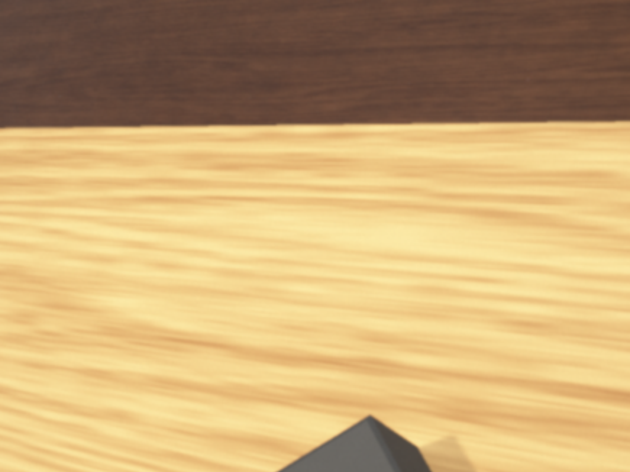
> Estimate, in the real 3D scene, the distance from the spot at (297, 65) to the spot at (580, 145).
123.9 cm
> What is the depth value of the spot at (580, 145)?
22.2 cm
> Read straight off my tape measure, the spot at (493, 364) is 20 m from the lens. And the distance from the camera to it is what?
20 m can't be right. It looks like about 20.3 cm.
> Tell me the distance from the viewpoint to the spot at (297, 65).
141.6 cm
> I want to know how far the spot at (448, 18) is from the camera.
133 cm
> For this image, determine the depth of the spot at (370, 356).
21.7 cm
